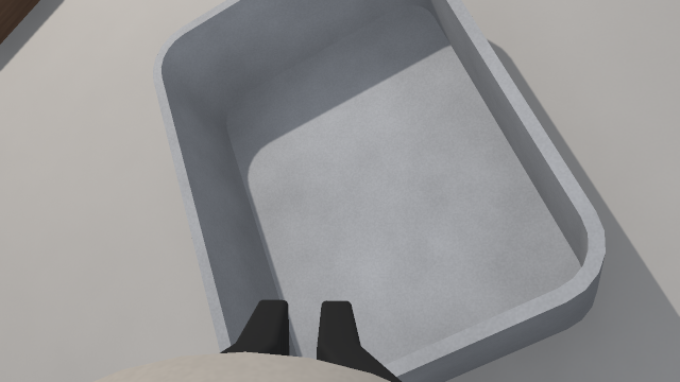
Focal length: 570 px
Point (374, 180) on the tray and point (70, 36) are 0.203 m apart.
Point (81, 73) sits 0.295 m from the camera.
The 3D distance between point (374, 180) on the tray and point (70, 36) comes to 0.203 m.
